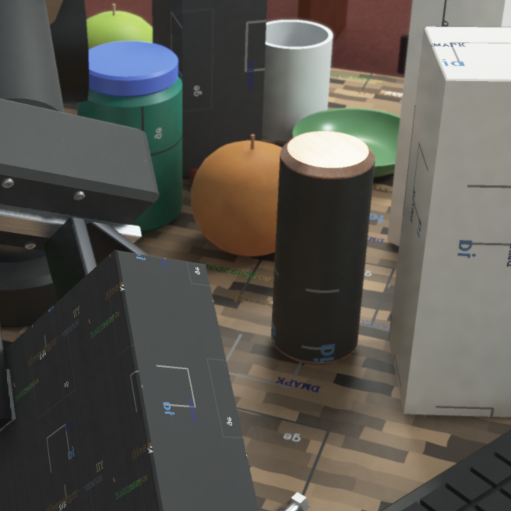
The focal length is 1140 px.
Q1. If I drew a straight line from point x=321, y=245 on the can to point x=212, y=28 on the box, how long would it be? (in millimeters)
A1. Somewhere around 254 mm.

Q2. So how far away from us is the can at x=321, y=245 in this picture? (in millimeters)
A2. About 639 mm from the camera.

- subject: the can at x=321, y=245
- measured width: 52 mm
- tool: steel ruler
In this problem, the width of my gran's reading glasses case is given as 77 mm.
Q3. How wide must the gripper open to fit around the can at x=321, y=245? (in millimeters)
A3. You said it's 52 mm.

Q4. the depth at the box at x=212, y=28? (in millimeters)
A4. Depth: 838 mm.

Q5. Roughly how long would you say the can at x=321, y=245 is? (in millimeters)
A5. It's 140 mm long.

